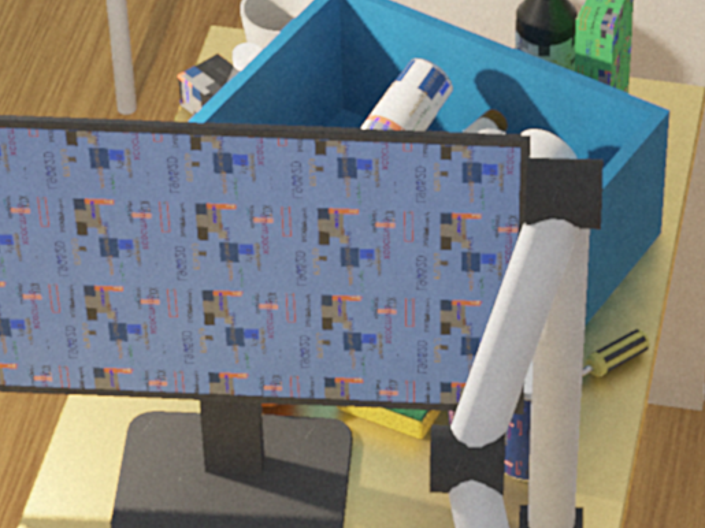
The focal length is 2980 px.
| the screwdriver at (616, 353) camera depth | 9.6 feet. |
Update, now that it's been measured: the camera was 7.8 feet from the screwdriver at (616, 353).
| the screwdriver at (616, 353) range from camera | 7.8 feet. |
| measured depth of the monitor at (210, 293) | 7.1 feet. |
